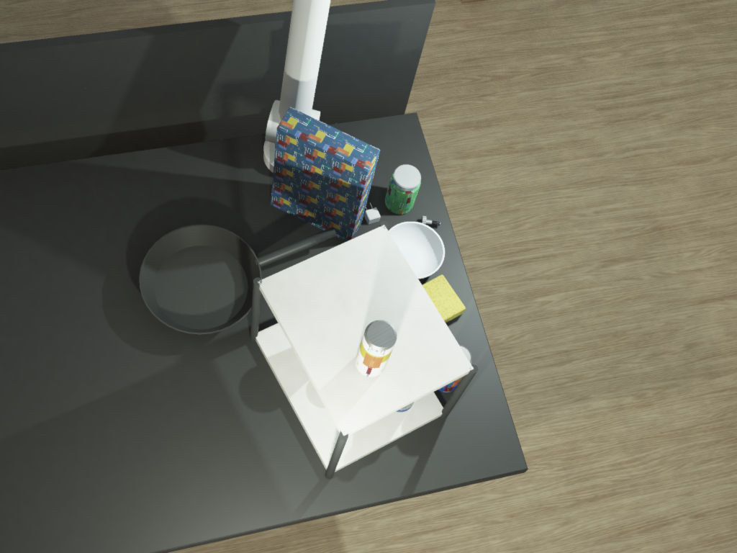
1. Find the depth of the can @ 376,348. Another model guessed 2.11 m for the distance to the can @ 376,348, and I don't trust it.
1.6 m.
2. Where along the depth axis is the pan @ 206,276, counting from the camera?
2.04 m.
